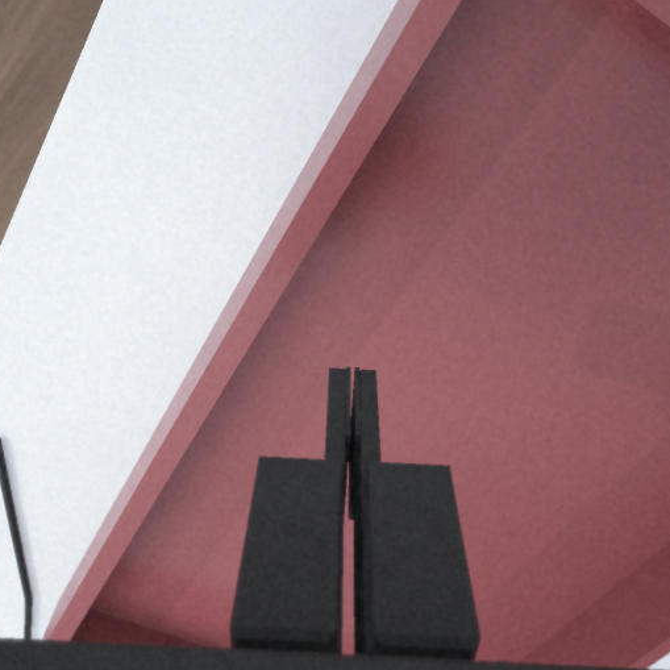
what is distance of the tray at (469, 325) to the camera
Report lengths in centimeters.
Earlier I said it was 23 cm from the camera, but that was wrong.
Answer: about 20.3 cm
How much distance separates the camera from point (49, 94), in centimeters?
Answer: about 16.9 cm
